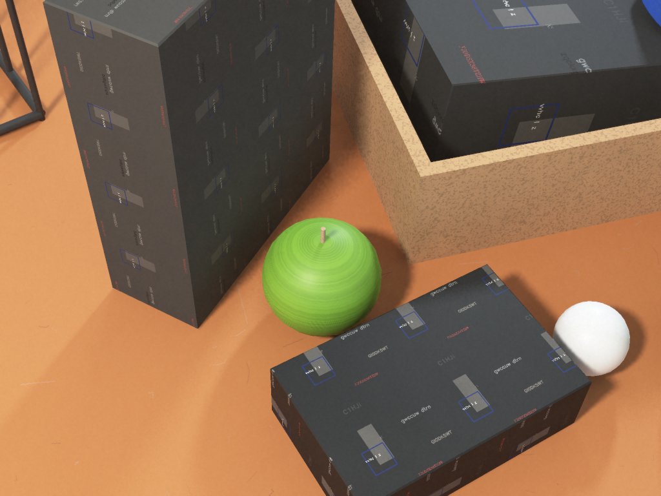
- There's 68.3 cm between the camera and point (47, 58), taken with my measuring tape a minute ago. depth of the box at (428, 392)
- Roughly 46.7 cm.
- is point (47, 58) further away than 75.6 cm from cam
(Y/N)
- N.
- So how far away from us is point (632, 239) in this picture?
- Roughly 58.8 cm.
